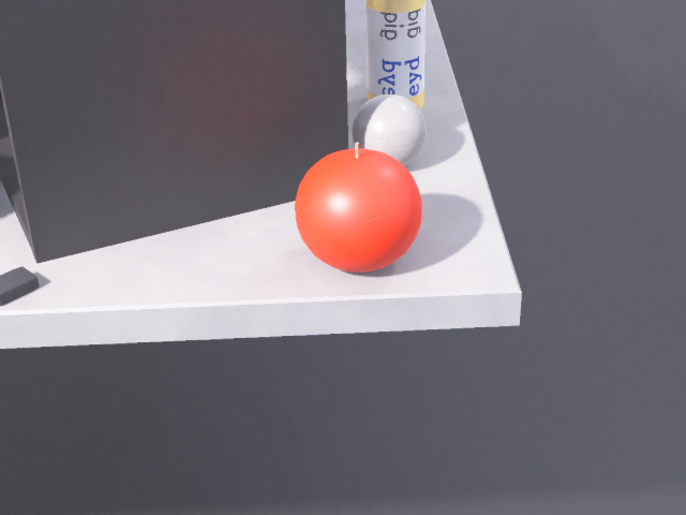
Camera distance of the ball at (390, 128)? 0.847 m.
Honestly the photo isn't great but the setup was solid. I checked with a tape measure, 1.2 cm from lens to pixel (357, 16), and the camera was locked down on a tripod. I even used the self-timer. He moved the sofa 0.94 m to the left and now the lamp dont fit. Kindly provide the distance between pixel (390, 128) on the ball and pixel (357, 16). 0.351 m.
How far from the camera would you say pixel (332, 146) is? 0.838 m.
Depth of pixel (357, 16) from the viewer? It looks closer to 1.165 m, so I'd double-check that 1.2 cm.
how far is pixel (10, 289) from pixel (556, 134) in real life 1.736 m.
